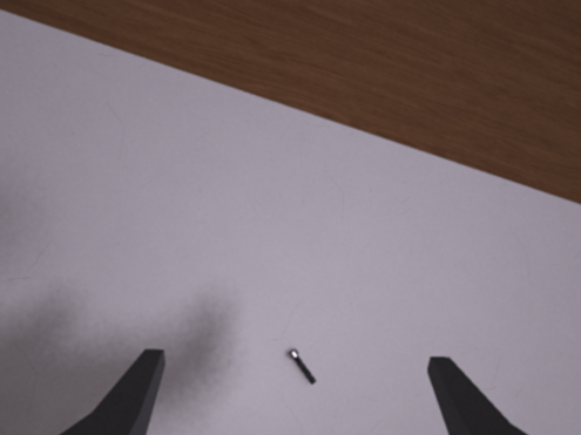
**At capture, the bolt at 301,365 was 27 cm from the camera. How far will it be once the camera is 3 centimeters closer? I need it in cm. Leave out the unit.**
24

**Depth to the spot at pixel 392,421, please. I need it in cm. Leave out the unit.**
28.3

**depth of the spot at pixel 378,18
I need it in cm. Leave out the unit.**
104.6

